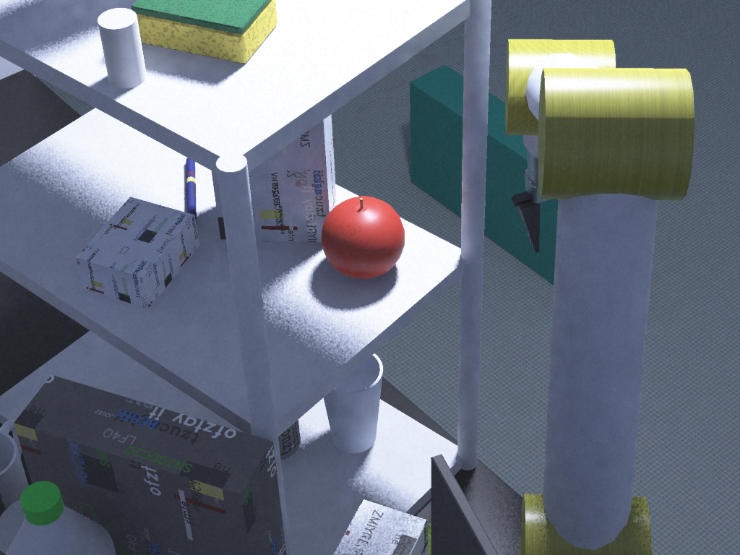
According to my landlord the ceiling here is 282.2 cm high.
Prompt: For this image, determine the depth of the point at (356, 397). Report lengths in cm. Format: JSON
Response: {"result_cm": 140.2}

